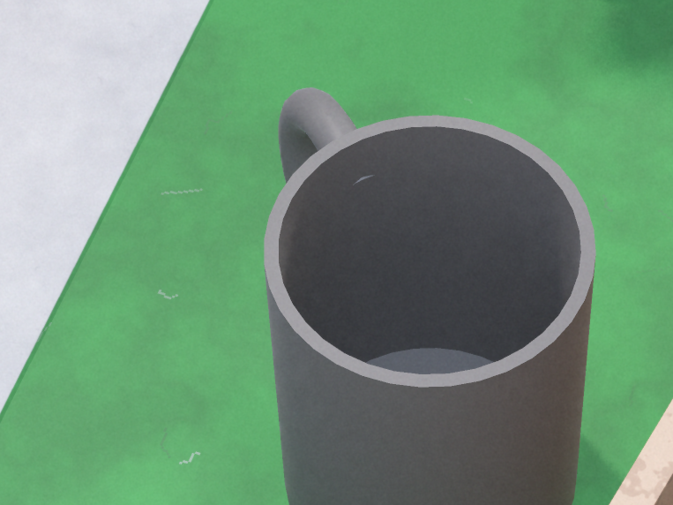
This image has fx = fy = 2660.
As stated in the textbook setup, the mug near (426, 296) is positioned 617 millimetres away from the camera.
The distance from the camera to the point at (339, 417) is 548 millimetres.
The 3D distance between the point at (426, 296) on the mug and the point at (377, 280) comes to 15 millimetres.
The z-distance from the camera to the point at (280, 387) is 571 millimetres.
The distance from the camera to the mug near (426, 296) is 617 millimetres.
